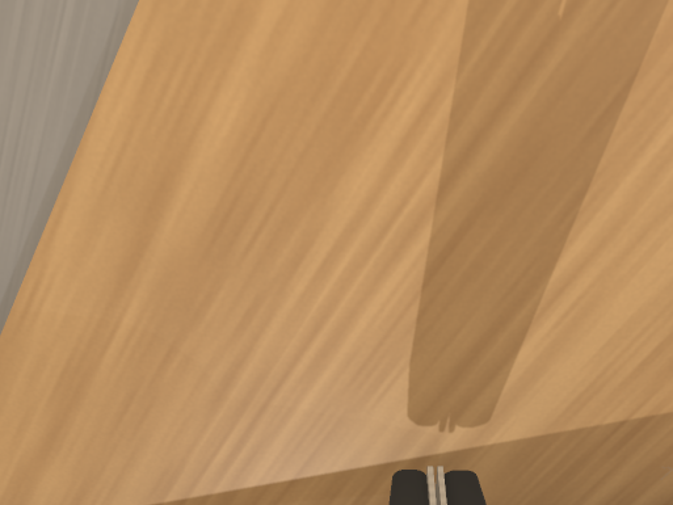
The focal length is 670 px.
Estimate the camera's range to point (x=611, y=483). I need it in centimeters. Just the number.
12.1
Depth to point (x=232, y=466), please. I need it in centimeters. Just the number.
12.5
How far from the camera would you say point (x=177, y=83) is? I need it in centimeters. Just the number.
9.1
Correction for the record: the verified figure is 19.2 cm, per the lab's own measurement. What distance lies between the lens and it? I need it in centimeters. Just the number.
19.2
